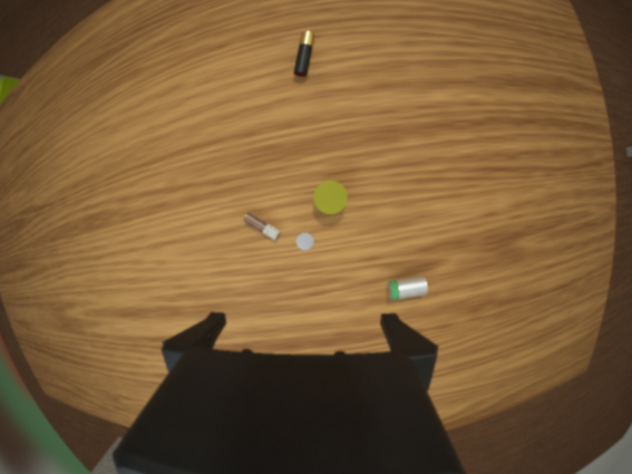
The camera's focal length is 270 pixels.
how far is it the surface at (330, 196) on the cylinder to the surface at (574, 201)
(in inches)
roughly 17 in
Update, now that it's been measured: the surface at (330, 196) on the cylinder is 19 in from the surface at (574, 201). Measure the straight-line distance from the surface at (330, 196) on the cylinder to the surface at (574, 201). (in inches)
19 in
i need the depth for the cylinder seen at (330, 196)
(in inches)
roughly 14 in
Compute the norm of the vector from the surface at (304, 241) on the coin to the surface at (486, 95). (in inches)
roughly 15 in
